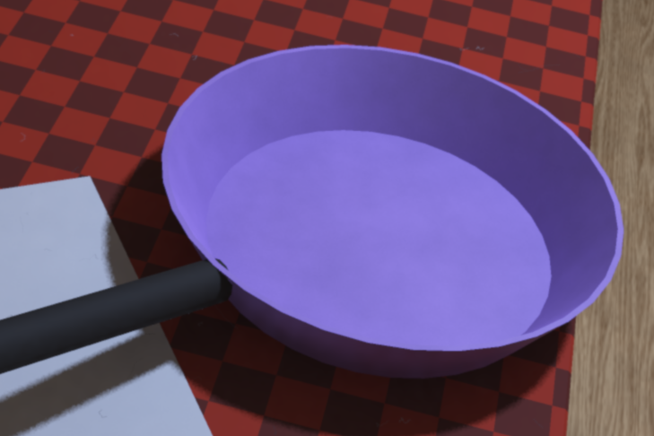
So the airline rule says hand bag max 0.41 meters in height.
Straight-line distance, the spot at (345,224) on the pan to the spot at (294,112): 0.08 meters.
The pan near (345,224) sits 0.77 meters from the camera.
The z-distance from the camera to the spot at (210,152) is 0.77 meters.
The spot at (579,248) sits 0.76 meters from the camera.
